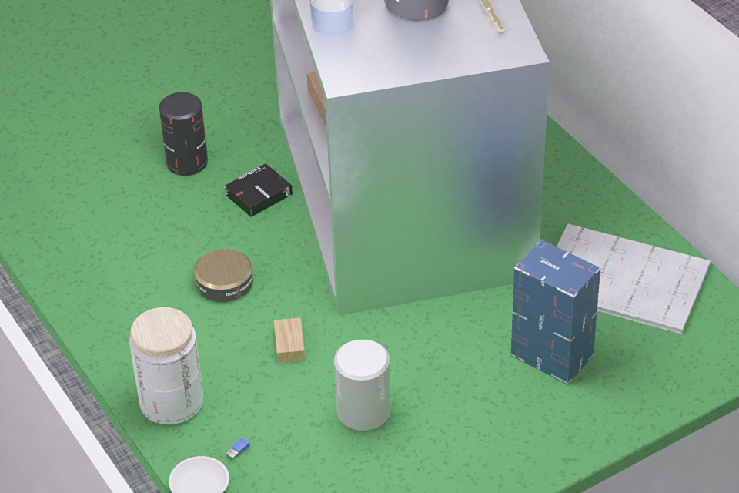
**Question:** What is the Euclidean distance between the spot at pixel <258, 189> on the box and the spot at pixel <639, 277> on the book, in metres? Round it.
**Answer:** ~0.6 m

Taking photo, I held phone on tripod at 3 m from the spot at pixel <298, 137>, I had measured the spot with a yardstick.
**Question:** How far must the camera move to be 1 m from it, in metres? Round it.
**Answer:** 2 m

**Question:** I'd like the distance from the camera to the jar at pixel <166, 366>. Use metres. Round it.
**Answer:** ~2.5 m

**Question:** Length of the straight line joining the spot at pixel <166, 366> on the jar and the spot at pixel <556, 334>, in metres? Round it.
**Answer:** ~0.5 m

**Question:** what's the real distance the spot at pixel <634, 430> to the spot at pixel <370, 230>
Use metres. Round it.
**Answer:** ~0.5 m

